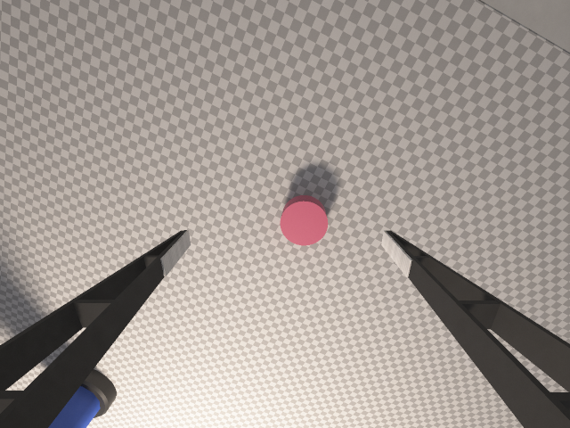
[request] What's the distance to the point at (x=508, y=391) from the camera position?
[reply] Around 2.2 in
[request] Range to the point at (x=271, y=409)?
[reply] Around 14.5 in
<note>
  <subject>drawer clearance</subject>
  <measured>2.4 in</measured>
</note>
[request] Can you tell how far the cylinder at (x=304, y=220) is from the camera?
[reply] Around 9.3 in
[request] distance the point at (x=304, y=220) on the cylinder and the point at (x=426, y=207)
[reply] Around 5 in
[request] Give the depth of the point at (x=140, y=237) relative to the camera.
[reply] Around 11.2 in
